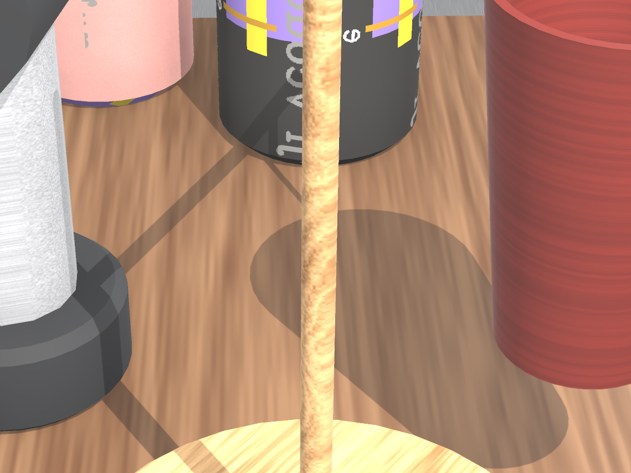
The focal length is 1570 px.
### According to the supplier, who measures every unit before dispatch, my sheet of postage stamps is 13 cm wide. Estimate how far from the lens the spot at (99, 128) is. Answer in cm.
The depth is 69.5 cm.

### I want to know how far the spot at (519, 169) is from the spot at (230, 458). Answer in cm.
About 14.7 cm, straight-line.

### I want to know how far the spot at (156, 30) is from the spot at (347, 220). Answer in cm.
Approximately 13.2 cm.

